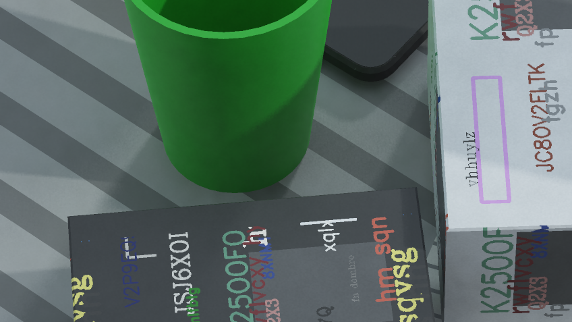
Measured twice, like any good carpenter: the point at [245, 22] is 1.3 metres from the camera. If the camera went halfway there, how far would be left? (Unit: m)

Going by the figure you gave, it's 0.65 metres.

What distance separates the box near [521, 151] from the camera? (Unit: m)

1.21 metres.

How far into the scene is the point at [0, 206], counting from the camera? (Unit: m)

The depth is 1.29 metres.

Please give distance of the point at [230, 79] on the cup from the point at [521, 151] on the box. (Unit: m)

Straight line: 0.11 metres.

